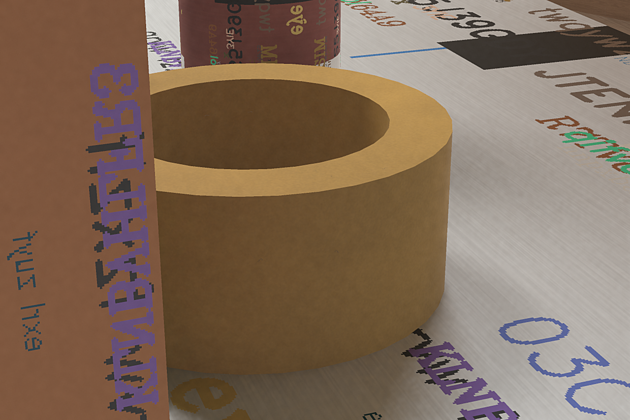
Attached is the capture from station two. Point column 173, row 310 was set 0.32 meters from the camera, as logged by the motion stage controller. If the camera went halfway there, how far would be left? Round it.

That would be 0.16 meters.

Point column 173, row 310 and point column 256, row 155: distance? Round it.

Straight line: 0.11 meters.

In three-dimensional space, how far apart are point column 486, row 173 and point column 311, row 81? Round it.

It comes to 0.1 meters.

